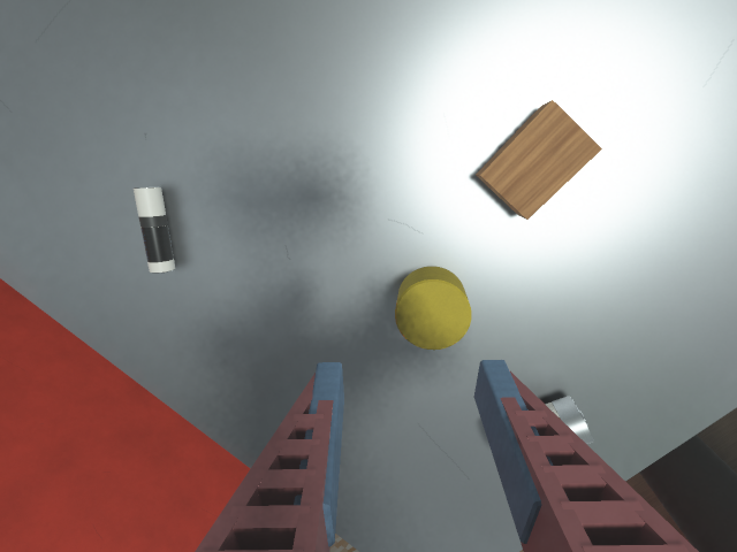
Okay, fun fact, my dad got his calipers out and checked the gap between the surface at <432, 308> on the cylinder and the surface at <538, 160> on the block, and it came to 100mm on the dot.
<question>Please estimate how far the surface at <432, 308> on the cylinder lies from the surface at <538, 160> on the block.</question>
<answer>100mm.</answer>
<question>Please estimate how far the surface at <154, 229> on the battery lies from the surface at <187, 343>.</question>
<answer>About 92mm.</answer>
